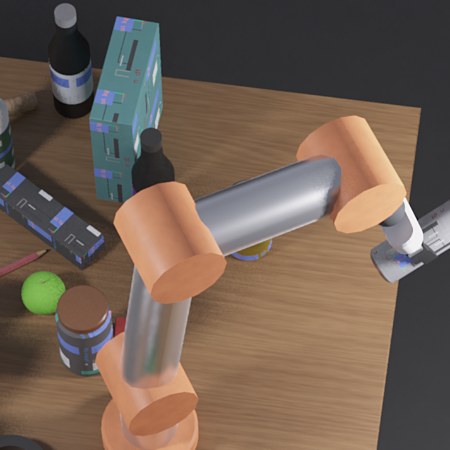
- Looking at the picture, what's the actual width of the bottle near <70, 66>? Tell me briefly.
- 0.06 meters or so.
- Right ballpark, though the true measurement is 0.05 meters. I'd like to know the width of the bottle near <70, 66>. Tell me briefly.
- The answer is 0.05 meters.
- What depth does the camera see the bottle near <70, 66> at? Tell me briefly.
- 3.14 meters from the camera.
